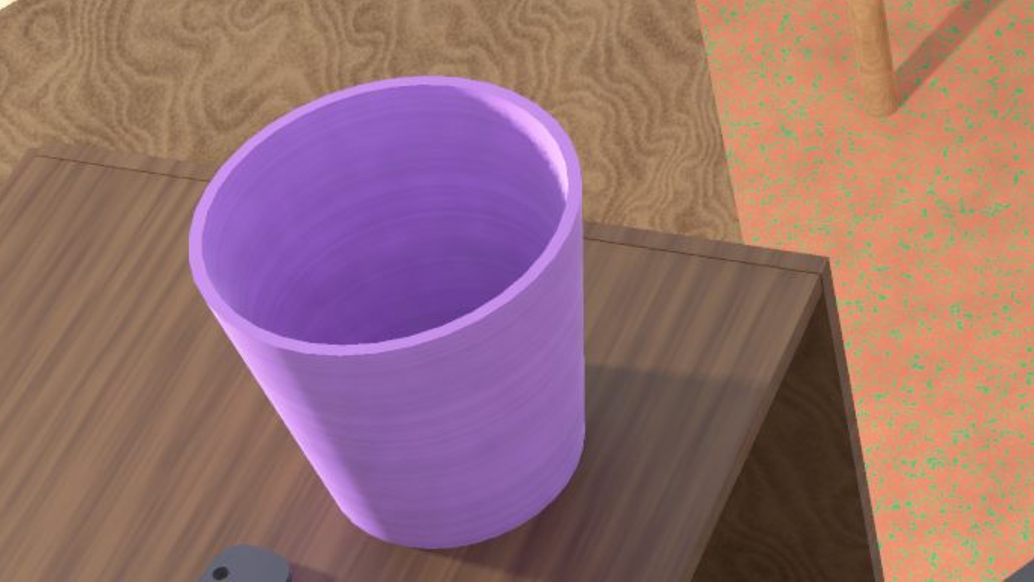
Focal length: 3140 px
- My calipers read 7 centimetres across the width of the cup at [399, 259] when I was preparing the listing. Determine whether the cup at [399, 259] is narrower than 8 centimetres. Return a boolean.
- true
